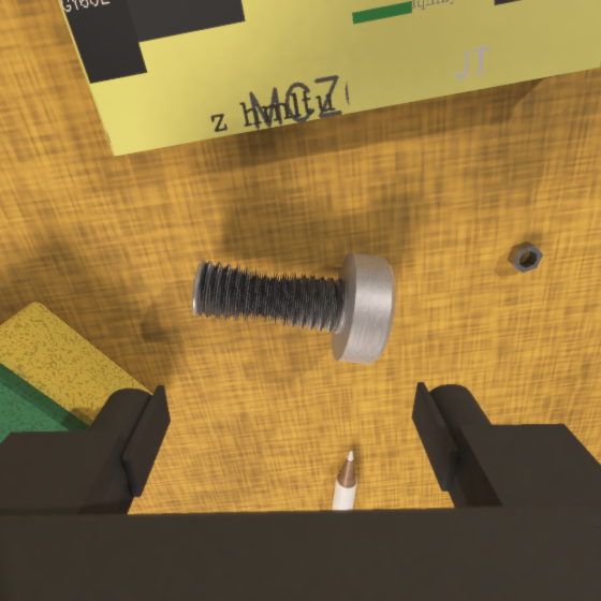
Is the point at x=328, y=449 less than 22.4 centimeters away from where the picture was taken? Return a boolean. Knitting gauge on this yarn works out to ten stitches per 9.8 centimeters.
True
